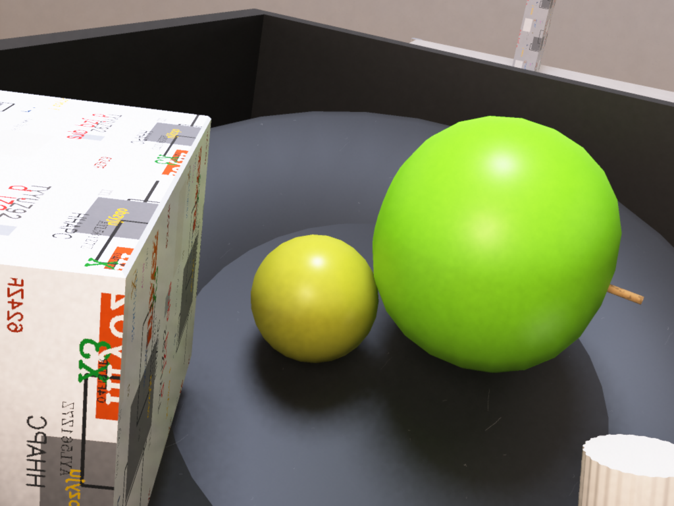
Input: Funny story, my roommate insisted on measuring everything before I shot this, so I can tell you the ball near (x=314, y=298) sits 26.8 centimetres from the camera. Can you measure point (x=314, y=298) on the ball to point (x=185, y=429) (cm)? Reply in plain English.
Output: It comes to 5.5 centimetres.
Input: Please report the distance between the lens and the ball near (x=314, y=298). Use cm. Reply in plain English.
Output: It's 26.8 centimetres away.
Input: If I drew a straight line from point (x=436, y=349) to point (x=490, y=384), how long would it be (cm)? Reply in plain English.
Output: Straight line: 4.1 centimetres.
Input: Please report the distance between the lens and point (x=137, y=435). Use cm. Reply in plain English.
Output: That's 17.8 centimetres.
